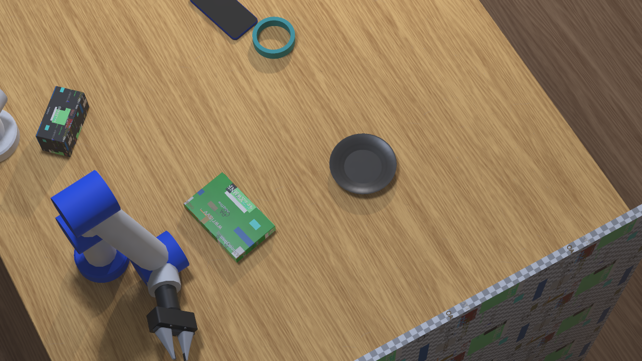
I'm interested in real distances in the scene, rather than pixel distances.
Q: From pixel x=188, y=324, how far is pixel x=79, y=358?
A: Roughly 0.24 m
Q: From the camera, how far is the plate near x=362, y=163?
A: Roughly 2.8 m
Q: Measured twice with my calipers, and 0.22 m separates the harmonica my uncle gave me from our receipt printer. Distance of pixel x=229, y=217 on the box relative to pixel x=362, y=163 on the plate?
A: Roughly 0.31 m
